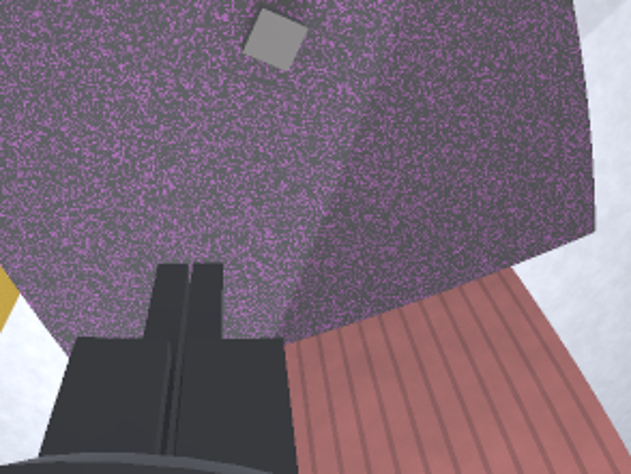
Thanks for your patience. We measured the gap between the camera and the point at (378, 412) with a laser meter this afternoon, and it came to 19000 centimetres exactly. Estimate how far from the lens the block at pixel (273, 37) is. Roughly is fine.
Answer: 31 centimetres
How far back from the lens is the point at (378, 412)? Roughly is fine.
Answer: About 69 centimetres, going by the photo. Is 19000 centimetres a typo?
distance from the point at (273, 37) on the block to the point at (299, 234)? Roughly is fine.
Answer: 16 centimetres
